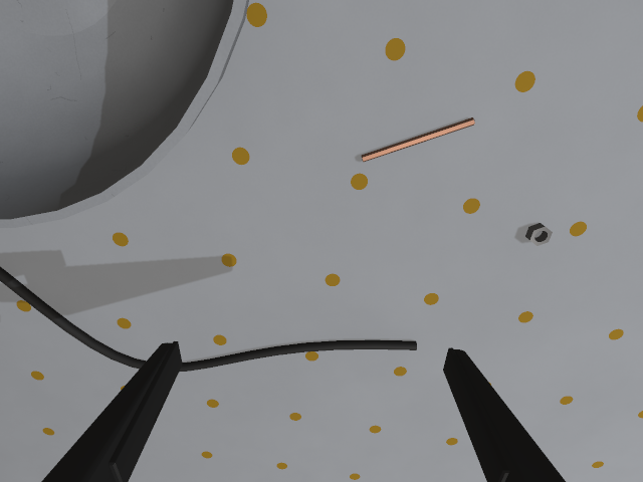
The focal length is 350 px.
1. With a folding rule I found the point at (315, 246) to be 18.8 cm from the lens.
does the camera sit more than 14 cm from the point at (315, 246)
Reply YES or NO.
YES
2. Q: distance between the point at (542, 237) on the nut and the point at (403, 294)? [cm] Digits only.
7.7
